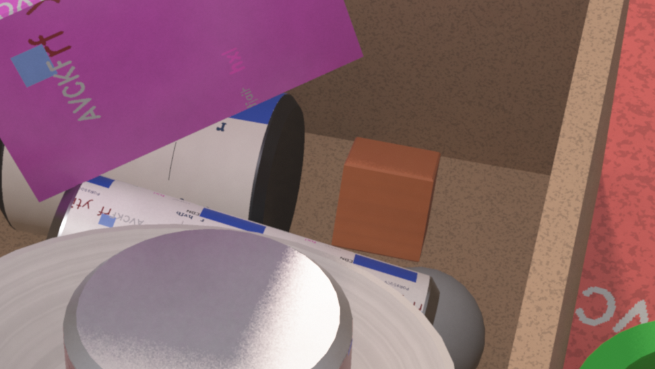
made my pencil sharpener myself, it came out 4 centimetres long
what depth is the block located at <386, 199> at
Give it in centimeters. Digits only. 60
